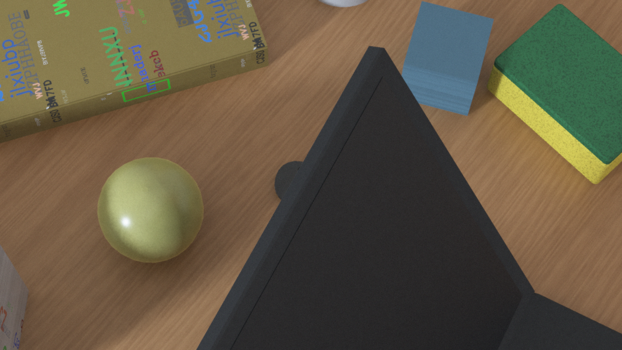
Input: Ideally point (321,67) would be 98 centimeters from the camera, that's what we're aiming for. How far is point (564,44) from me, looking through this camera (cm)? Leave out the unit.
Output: 70.1
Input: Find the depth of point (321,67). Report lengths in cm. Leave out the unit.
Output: 73.2
